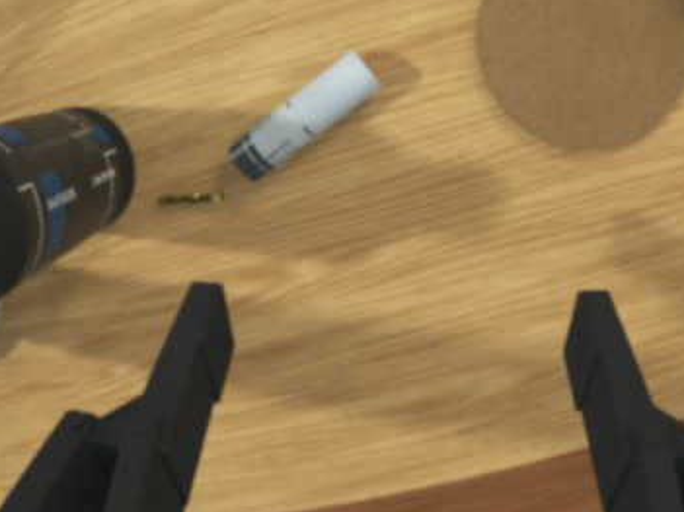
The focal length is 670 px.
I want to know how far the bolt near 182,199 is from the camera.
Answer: 0.283 m.
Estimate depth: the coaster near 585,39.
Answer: 0.247 m.
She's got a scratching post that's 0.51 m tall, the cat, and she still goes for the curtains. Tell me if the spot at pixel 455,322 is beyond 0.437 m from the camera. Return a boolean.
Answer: False
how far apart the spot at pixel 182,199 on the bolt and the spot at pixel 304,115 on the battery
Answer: 0.069 m.
